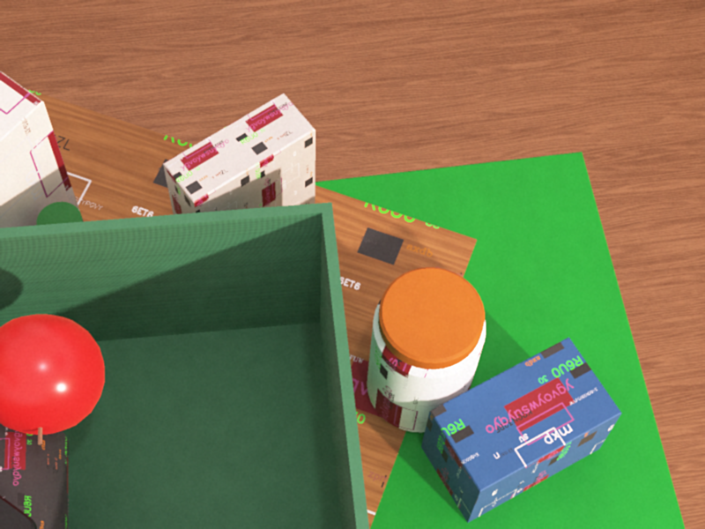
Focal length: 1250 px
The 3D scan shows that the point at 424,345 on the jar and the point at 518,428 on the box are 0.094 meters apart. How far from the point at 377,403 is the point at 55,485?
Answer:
I get 0.236 meters.
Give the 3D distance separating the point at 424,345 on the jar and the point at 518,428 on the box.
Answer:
0.094 meters
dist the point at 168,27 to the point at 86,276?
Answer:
It comes to 1.465 meters.
